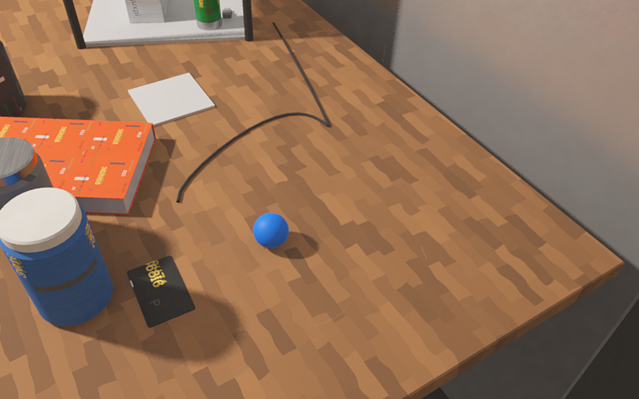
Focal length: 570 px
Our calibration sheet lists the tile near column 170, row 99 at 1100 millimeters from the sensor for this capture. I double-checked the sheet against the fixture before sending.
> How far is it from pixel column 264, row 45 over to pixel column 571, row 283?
approx. 799 millimeters
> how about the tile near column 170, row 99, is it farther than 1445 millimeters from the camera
nope
